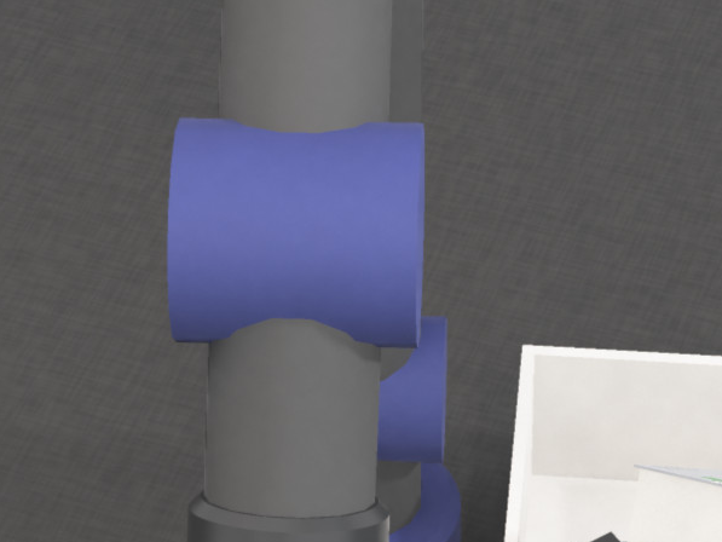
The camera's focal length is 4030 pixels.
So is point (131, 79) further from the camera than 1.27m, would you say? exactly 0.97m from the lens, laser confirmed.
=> Nope
